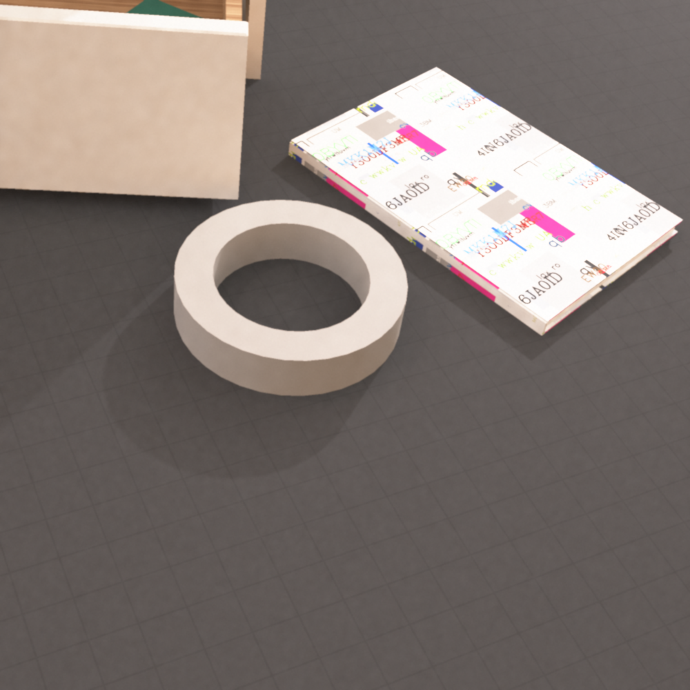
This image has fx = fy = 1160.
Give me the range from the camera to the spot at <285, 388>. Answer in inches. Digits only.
20.9

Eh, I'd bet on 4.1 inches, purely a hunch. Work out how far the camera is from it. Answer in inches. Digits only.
20.9

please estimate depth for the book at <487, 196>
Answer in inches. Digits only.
25.2

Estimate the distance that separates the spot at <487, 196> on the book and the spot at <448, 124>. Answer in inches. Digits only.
2.6

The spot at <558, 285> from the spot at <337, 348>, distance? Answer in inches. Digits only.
5.4

